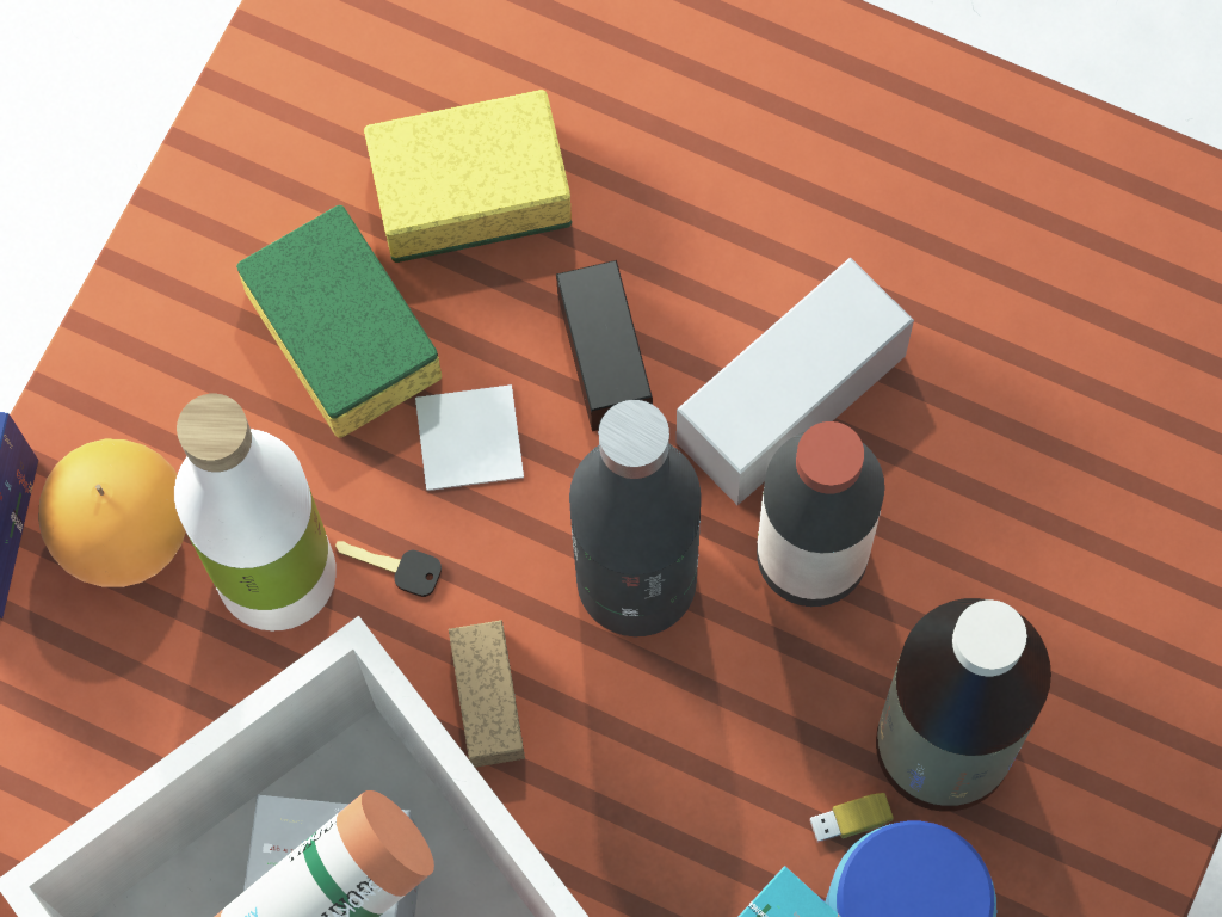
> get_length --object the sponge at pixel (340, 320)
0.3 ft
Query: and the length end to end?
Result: 0.3 ft
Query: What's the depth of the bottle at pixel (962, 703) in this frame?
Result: approx. 3.8 ft
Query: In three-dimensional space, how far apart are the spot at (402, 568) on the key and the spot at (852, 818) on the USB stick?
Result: approx. 0.7 ft
